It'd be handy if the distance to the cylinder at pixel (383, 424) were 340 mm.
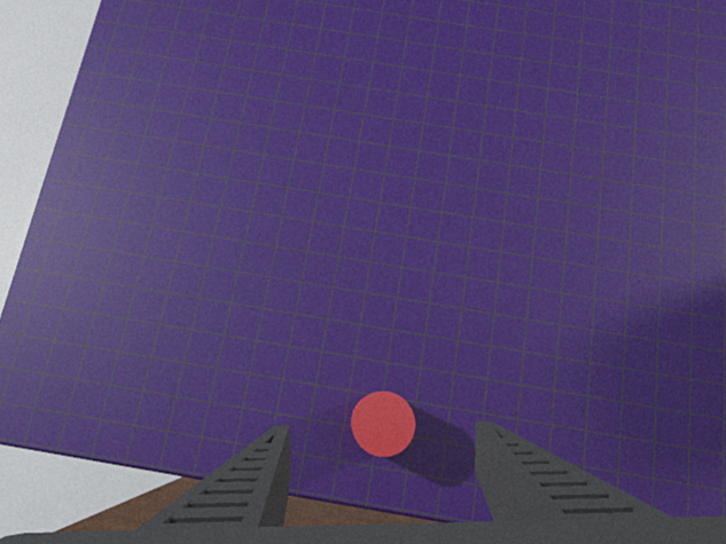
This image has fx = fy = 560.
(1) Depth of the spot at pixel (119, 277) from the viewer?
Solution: 342 mm
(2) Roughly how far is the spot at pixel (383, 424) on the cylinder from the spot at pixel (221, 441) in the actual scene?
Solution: 97 mm
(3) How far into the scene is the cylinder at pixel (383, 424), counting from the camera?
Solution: 299 mm
